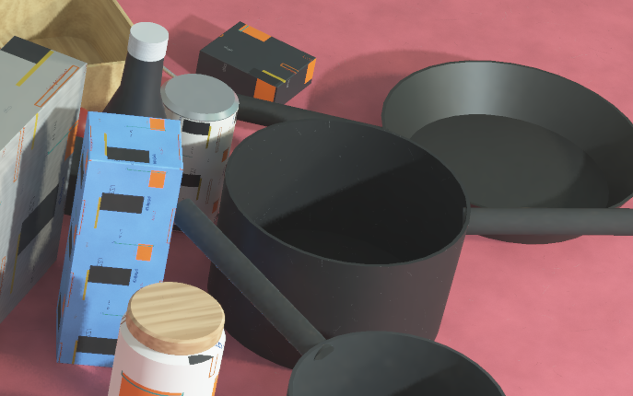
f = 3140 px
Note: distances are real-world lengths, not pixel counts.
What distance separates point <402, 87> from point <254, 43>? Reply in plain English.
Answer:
As the crow flies, point <402, 87> to point <254, 43> is 14 centimeters.
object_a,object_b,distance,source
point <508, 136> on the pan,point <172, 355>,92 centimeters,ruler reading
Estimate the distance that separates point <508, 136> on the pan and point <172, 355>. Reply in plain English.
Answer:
The 3D distance between point <508, 136> on the pan and point <172, 355> comes to 92 centimeters.
